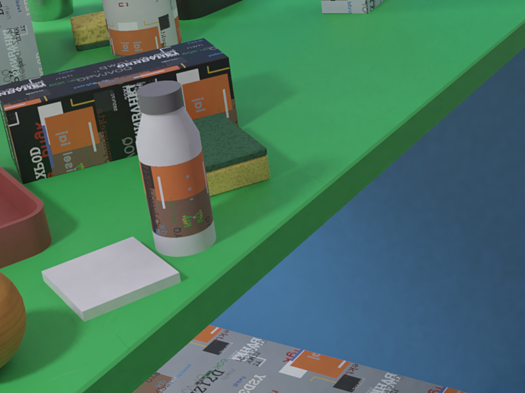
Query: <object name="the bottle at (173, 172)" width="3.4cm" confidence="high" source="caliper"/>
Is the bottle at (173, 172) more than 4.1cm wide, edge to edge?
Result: nope
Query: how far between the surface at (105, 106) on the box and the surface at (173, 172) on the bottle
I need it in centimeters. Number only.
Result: 15.8
